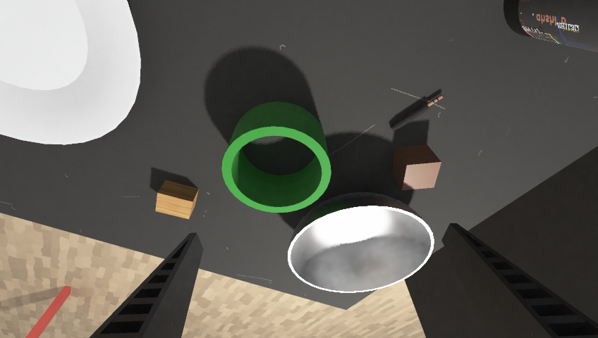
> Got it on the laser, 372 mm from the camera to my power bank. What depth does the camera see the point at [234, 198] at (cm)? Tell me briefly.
Somewhere near 28.9 cm.
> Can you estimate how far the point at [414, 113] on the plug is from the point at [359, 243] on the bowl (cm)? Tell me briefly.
approx 18.9 cm
